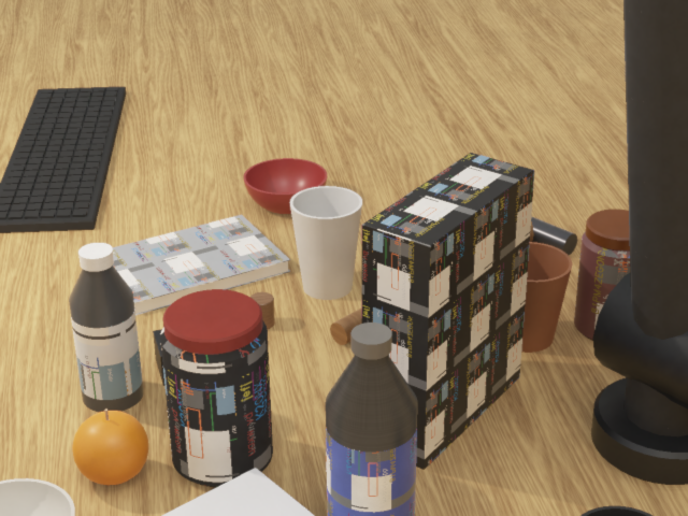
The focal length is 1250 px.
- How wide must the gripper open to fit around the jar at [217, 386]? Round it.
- approx. 0.09m
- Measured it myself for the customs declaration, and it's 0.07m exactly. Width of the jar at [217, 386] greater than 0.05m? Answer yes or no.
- yes
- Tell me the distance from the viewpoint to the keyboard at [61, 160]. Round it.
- approx. 1.32m
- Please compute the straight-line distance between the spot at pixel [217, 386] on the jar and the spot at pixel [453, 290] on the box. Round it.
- approx. 0.17m
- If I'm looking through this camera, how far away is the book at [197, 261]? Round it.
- approx. 1.13m
